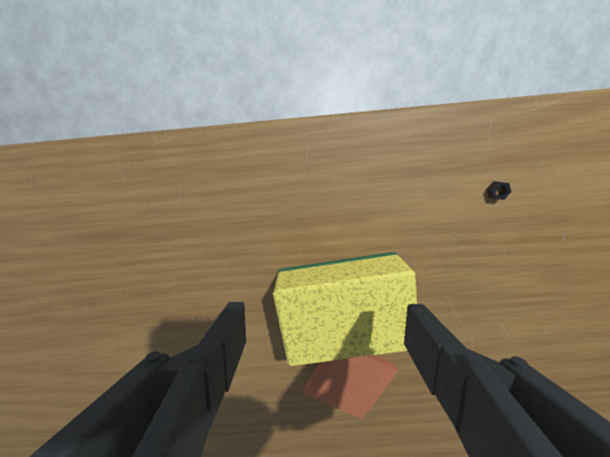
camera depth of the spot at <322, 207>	0.2 m
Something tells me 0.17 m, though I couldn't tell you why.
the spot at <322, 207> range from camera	0.2 m
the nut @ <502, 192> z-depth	0.2 m
